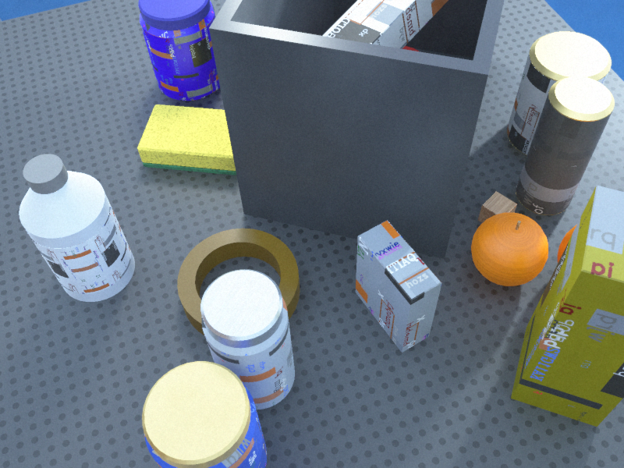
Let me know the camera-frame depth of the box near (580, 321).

418 mm

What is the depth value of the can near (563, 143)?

560 mm

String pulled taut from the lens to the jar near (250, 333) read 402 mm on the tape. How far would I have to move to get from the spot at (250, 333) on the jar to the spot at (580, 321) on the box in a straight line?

195 mm

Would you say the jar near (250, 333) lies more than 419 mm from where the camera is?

no

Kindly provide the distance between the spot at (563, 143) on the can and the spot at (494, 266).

110 mm

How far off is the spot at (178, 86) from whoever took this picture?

671 mm

